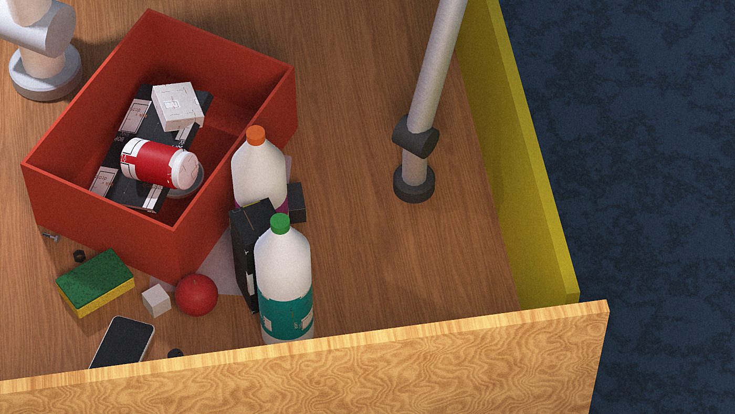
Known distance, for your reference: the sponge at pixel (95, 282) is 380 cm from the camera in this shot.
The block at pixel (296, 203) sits 392 cm from the camera.
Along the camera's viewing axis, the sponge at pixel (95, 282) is 380 cm out.
